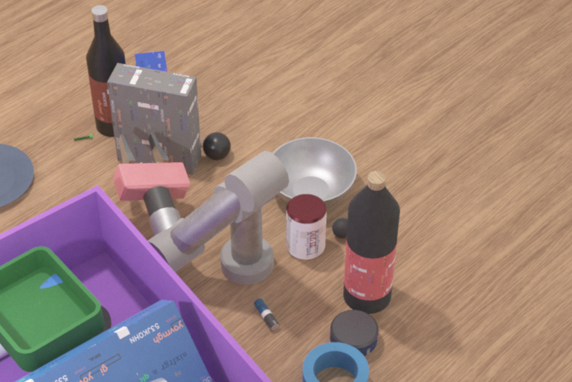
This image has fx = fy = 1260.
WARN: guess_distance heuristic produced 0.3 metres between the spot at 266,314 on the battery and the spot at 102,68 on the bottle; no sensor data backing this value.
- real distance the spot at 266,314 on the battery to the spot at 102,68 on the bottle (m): 0.6
